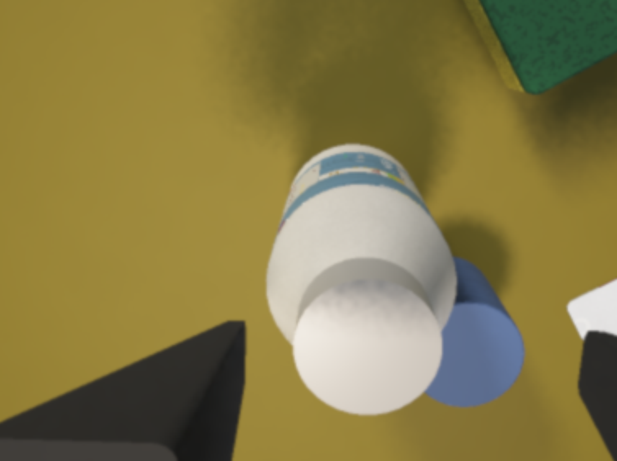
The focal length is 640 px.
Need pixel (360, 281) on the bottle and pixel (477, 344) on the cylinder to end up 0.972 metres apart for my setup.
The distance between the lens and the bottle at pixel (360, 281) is 0.126 metres.
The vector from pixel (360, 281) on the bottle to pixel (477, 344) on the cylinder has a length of 0.089 metres.
